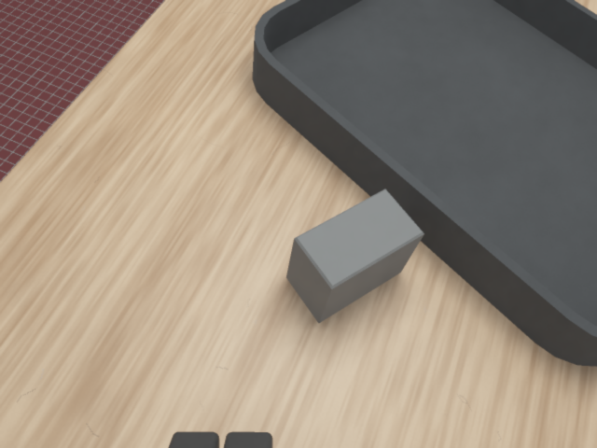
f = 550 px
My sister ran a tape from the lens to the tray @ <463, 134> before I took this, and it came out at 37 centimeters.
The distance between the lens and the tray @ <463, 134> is 37 centimeters.
